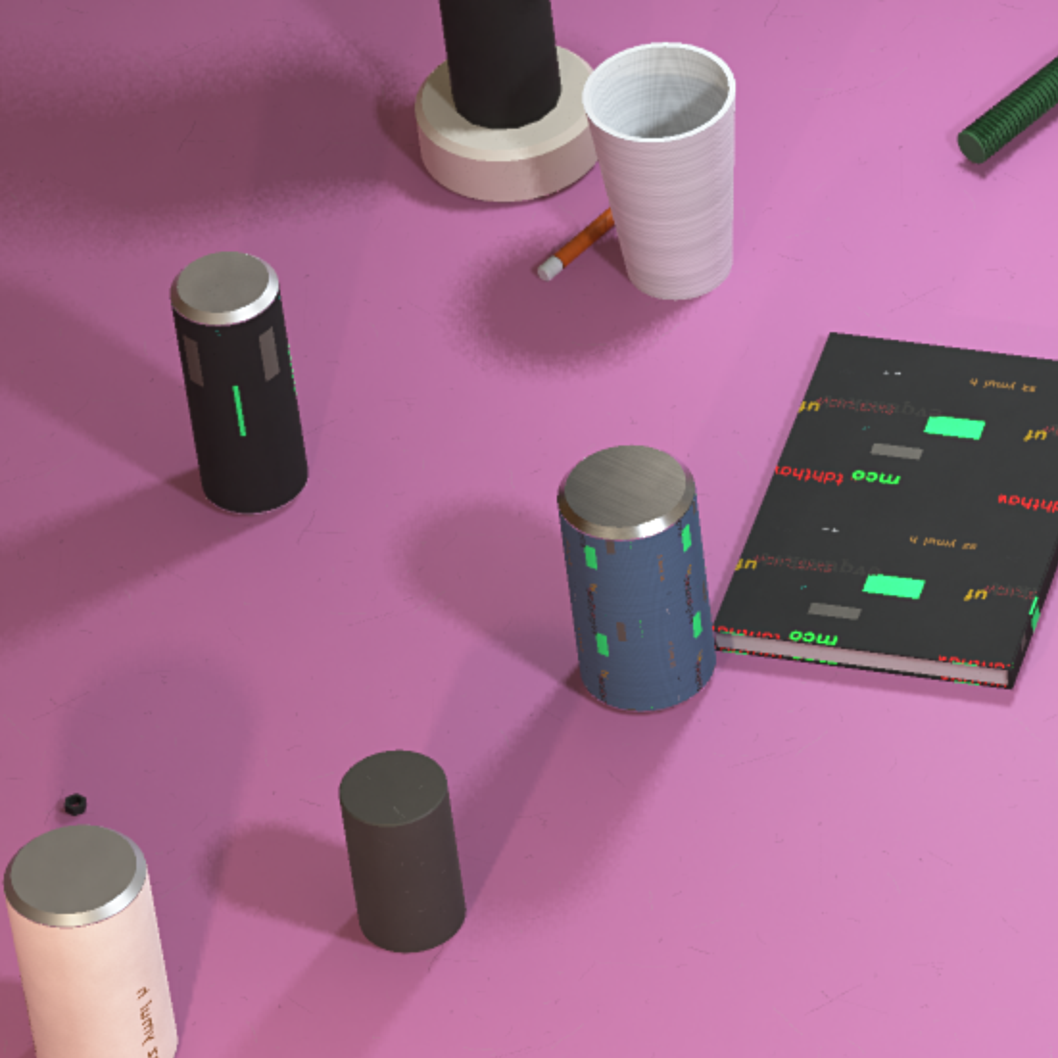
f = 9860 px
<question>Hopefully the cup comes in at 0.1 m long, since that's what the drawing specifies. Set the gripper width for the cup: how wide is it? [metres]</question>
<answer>Approximately 0.07 m.</answer>
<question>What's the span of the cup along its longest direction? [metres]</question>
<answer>It's about 0.13 m long.</answer>
